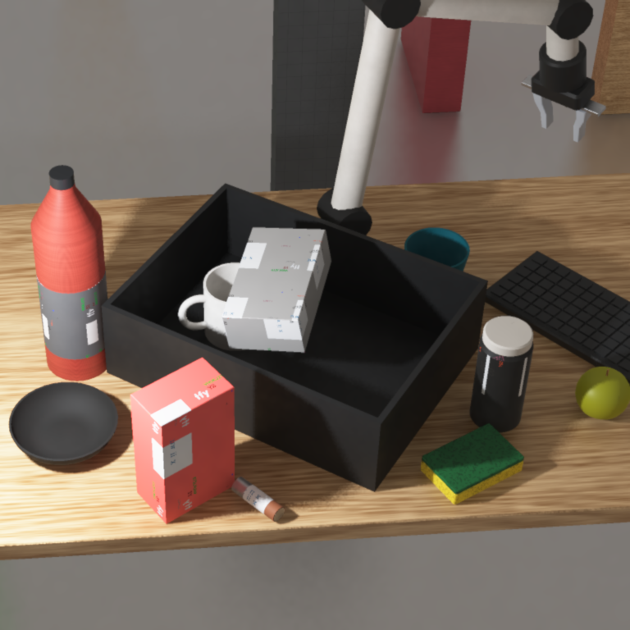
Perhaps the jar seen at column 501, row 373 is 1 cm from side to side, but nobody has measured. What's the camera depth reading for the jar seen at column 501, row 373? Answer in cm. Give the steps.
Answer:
Physical size ≈ 6.4 cm
Edges: (476, 369), (528, 378)
Size in pixels = √((528 − 476)² + (378 − 369)²) = 53 px
Focal length ≈ 1530 px
Depth = focal length × physical size ÷ size in pixels = 1530 × 6.4 ÷ 53 = 184.8 cm
